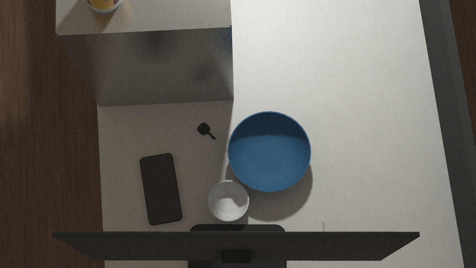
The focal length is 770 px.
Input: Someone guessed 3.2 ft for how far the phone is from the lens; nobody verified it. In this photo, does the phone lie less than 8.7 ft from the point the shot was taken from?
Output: Yes
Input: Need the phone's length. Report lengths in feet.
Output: About 0.5 ft
